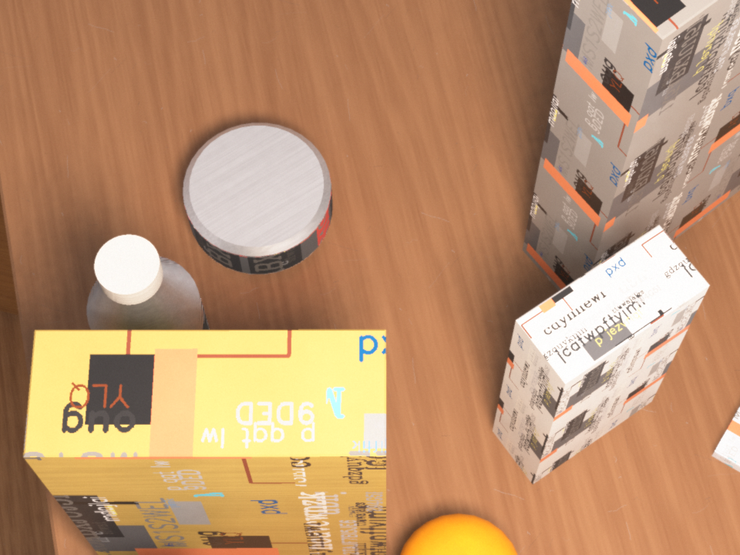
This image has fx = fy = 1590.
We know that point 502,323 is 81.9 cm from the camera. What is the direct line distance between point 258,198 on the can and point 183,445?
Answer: about 22.9 cm
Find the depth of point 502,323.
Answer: 81.9 cm
